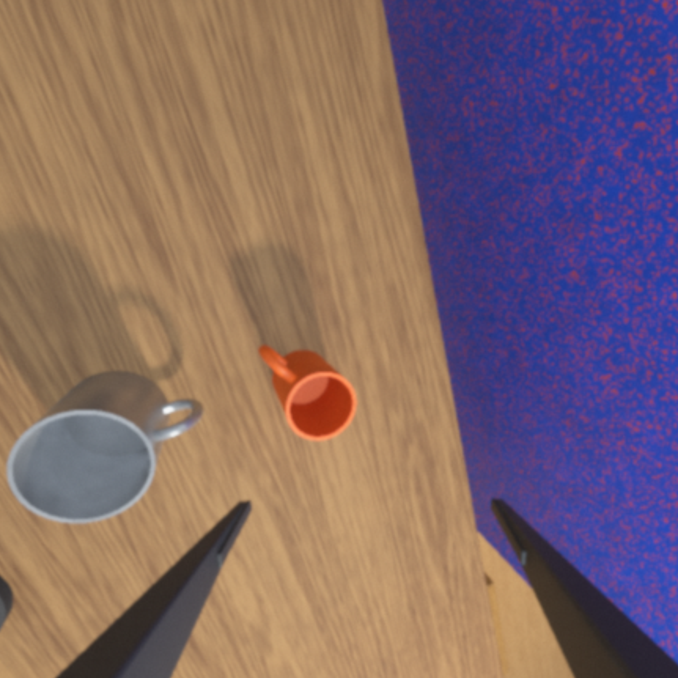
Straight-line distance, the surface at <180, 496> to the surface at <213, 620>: 6.9 inches.
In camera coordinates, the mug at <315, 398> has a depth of 17.9 inches.
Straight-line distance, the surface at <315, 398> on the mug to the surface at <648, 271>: 19.5 inches.
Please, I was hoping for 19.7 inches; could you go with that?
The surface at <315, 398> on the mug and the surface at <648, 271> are 19.5 inches apart.
